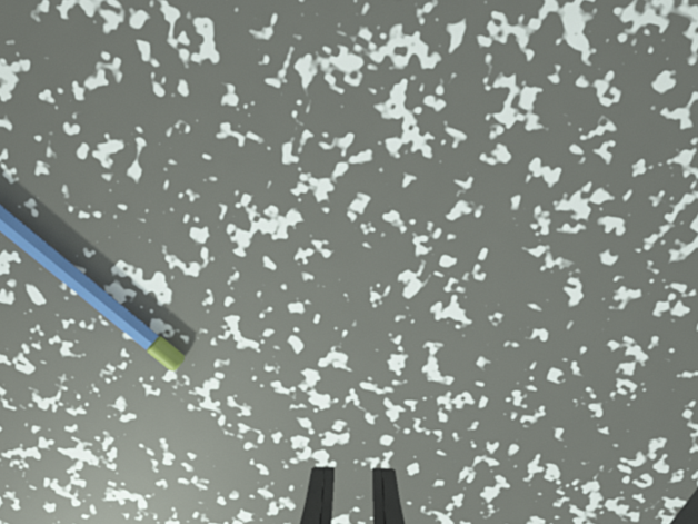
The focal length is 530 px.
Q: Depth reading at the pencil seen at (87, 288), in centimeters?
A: 20.5
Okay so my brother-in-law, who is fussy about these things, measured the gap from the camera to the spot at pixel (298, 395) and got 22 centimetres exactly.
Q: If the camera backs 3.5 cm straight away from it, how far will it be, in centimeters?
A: 25.5
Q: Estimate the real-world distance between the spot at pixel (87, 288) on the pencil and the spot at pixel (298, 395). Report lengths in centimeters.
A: 9.2
